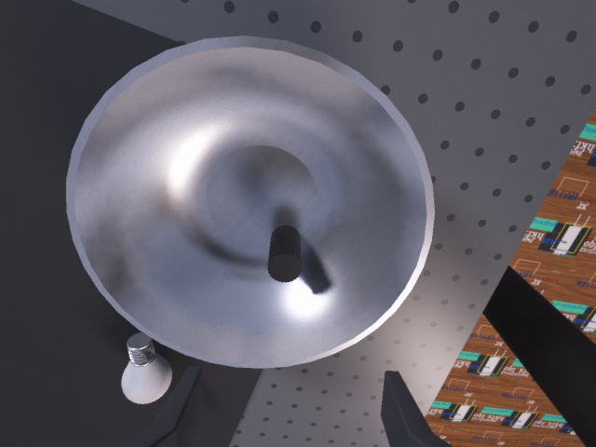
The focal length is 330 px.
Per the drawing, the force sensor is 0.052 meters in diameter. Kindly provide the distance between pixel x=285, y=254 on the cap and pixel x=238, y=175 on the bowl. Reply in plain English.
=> The distance is about 0.046 meters.
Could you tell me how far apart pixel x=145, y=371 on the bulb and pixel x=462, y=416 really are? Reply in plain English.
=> My estimate is 1.946 meters.
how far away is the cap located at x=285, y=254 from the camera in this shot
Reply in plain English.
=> The camera is 0.148 meters from the cap located at x=285, y=254.
